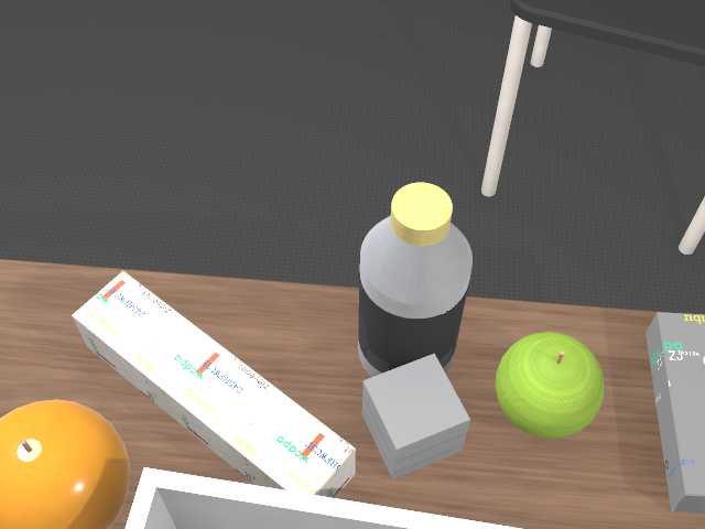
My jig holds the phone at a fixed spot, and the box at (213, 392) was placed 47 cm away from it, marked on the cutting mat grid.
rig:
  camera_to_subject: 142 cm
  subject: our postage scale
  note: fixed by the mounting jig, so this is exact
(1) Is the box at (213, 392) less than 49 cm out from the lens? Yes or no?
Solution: yes
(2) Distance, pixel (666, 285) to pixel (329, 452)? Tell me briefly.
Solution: The distance from pixel (666, 285) to pixel (329, 452) is 121 cm.
